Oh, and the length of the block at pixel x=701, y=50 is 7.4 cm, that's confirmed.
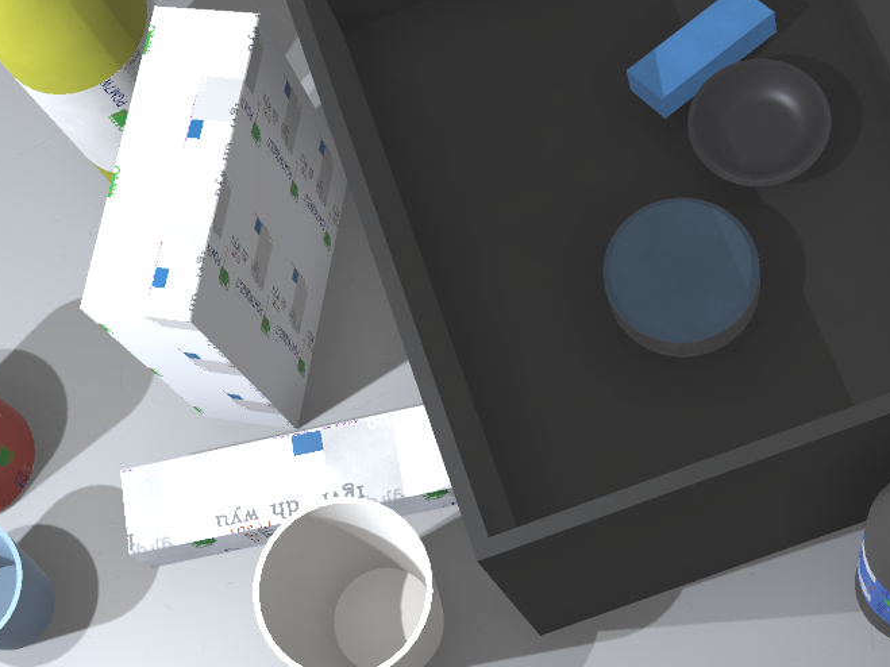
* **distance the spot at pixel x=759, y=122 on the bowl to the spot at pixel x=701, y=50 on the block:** 4.4 cm
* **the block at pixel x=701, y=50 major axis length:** 7.4 cm
